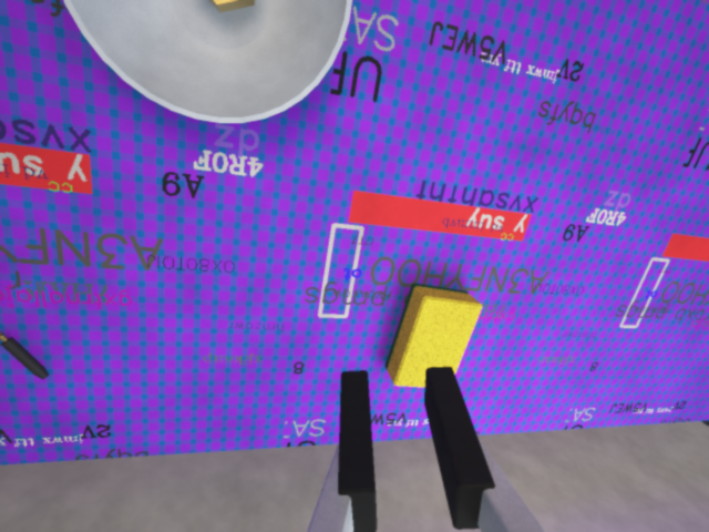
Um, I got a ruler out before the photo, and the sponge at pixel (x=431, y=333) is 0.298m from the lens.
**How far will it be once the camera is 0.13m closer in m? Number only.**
0.168

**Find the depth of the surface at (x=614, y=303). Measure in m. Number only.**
0.372

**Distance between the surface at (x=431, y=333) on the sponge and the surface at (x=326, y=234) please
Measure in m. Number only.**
0.115

